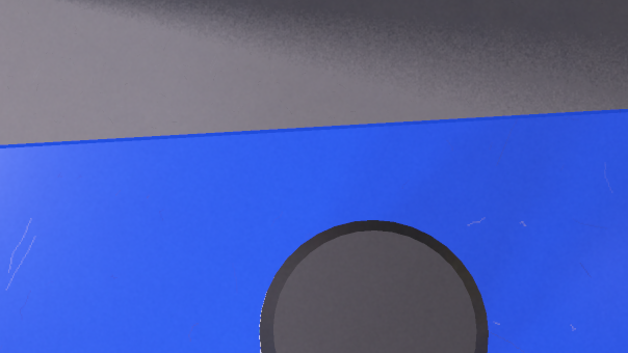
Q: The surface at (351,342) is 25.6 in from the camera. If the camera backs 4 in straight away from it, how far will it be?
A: Going by the figure you gave, it's 29.6 in.
